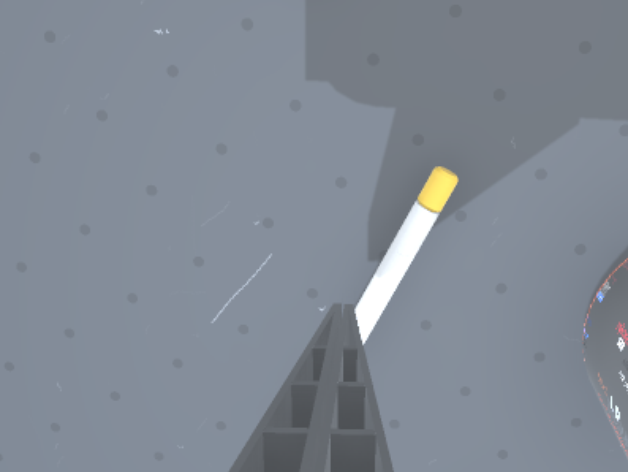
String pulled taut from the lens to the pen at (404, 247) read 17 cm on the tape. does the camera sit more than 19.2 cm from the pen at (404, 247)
No.
